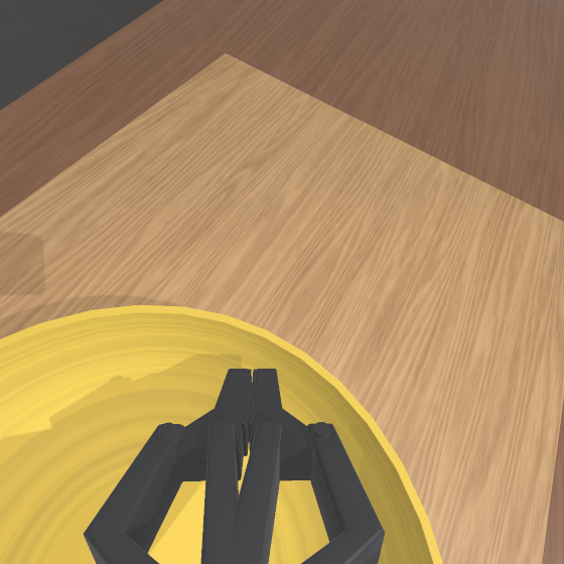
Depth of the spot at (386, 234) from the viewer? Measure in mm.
232 millimetres
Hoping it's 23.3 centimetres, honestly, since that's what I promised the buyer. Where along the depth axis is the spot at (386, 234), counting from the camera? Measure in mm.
232 millimetres
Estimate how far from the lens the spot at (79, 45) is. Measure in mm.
574 millimetres
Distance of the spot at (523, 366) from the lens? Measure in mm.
200 millimetres
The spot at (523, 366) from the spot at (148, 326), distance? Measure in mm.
205 millimetres
